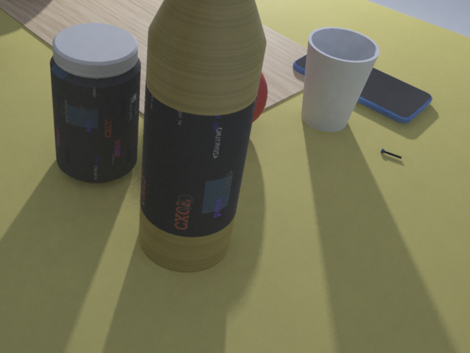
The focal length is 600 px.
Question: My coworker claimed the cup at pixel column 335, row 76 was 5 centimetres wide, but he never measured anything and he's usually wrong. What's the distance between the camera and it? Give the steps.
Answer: Real size ≈ 6.2 cm
Edges: (306, 66), (361, 91)
Size in pixels = √((361 - 306)² + (91 - 66)²) = 60 px
Depth = focal length × real size / size in pixels = 600 × 6.2 / 60 = 62.0 cm
